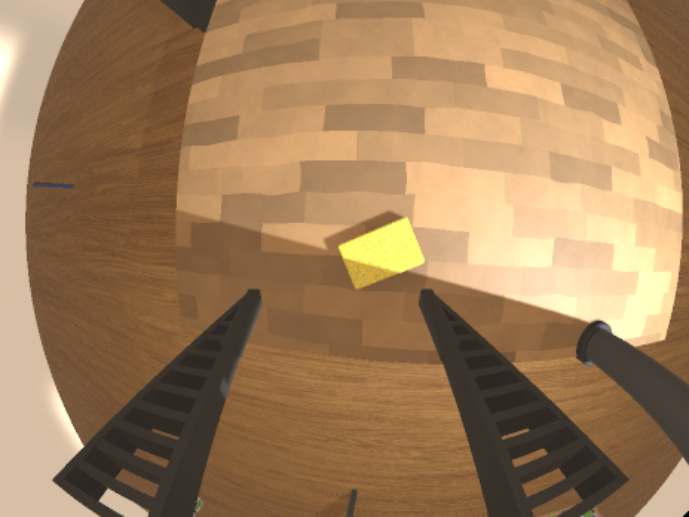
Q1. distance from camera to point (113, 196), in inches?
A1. 49.7

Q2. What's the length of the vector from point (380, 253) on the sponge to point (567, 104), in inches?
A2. 17.7

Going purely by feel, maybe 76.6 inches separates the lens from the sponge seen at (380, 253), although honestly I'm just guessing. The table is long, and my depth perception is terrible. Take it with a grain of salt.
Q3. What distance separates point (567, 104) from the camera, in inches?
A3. 12.3

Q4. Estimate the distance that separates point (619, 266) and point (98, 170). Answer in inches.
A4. 100.3

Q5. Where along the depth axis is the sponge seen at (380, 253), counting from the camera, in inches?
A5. 14.9

